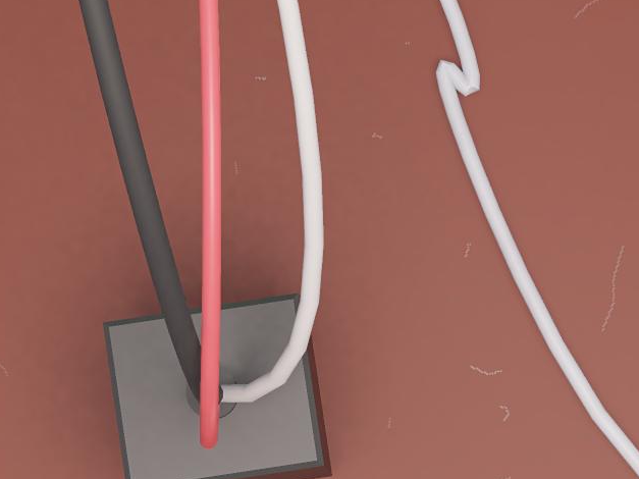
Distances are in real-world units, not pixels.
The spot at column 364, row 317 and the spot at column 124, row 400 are 5.3 inches apart.
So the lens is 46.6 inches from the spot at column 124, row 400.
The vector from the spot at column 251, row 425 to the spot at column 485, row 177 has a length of 6.2 inches.
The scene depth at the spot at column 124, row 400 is 46.6 inches.
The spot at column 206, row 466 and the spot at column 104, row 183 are 6.1 inches apart.
